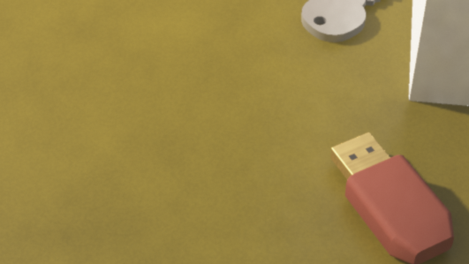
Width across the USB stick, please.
About 1.8 cm.
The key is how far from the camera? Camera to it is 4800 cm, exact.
4800 cm can't be right. It looks like about 29 cm.
